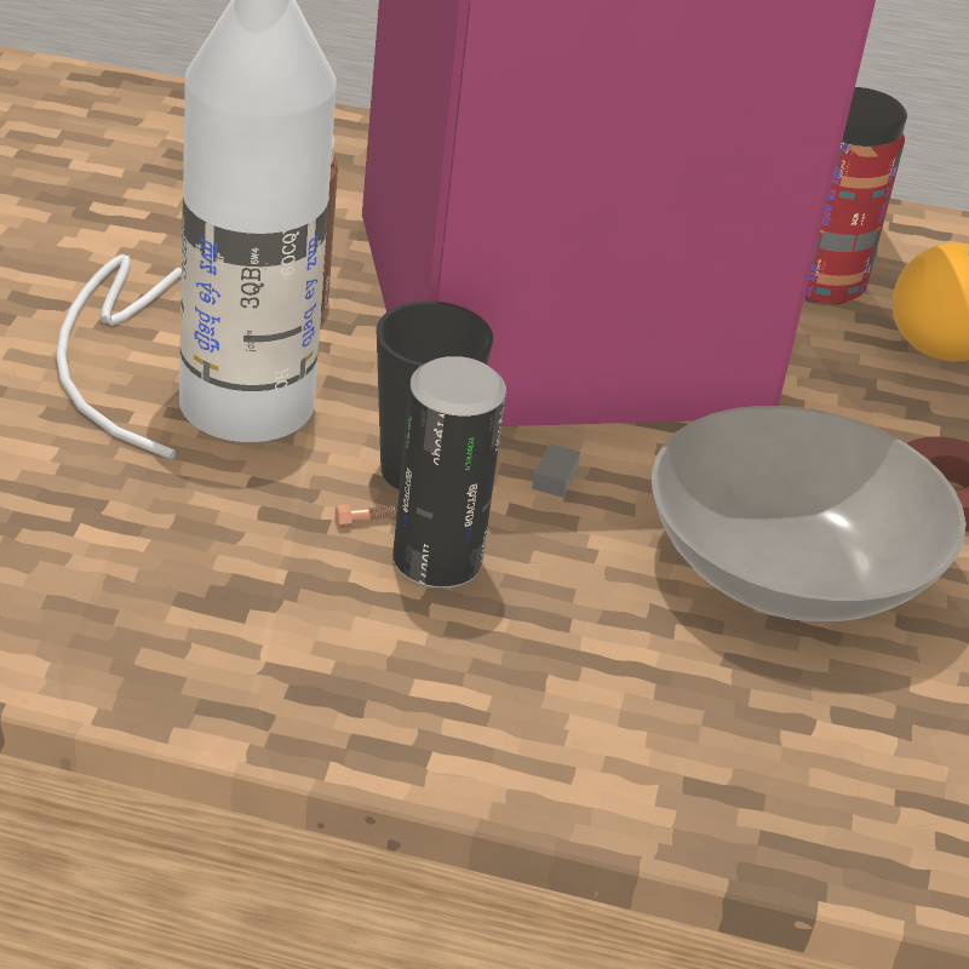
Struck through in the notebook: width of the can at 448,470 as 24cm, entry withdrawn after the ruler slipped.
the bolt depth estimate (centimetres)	128
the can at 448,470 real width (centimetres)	5
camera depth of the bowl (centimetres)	129
